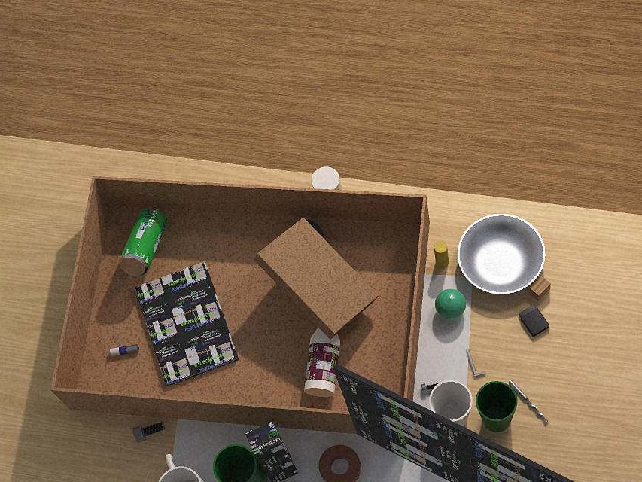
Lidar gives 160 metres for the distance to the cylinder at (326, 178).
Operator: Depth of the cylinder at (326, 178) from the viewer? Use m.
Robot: Roughly 2.56 metres. The 160 metres figure must have the wrong number or unit.
